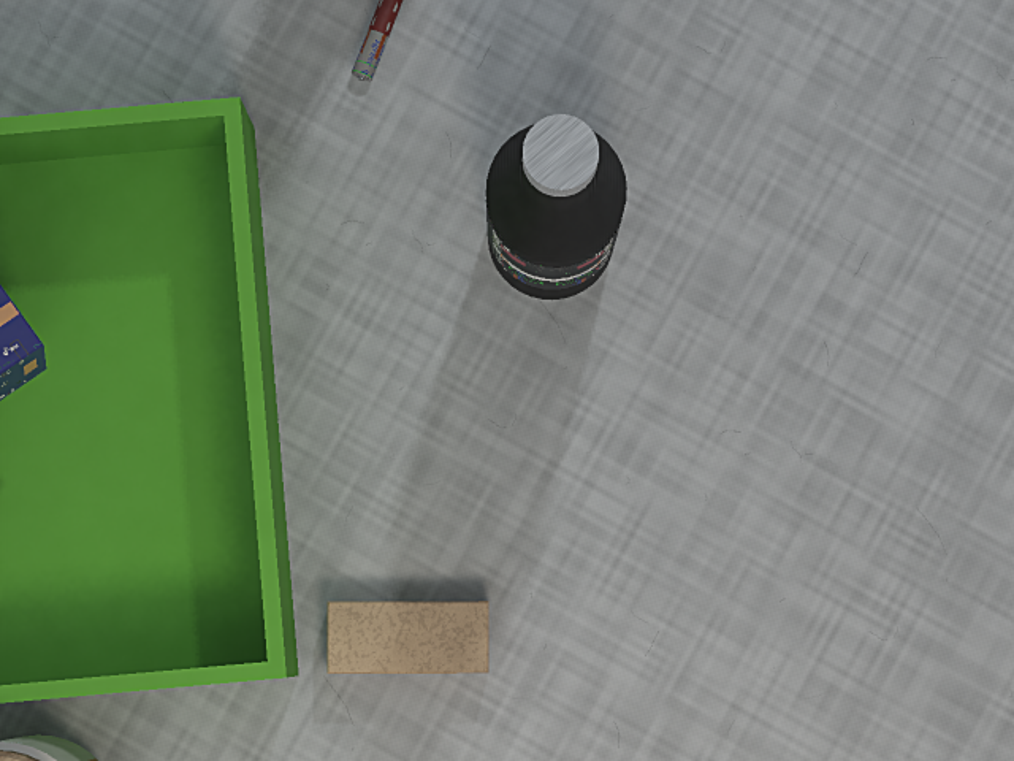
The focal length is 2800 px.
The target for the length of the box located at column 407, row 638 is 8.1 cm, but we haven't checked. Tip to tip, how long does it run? 7.4 cm.
